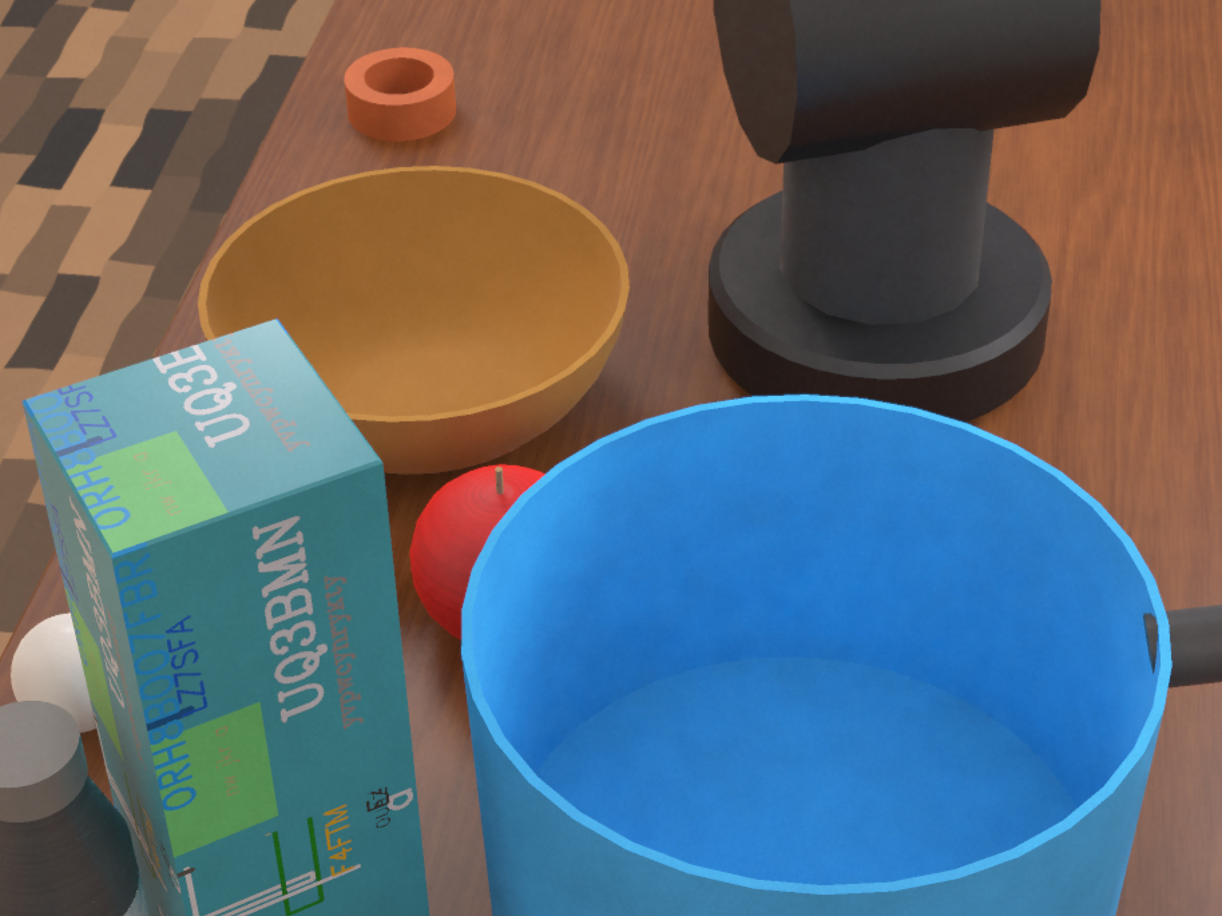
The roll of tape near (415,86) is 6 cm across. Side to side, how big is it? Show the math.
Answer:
Actual size = 6.0 cm, as given
No estimate is needed, so the answer is 6.0 cm.
